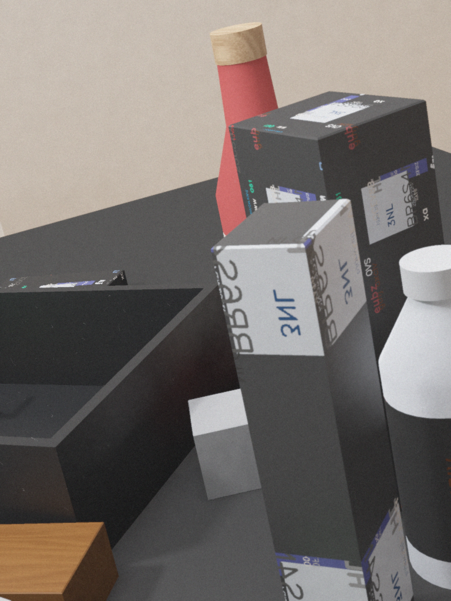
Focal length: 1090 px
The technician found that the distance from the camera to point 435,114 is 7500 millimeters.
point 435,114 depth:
7500 millimeters.
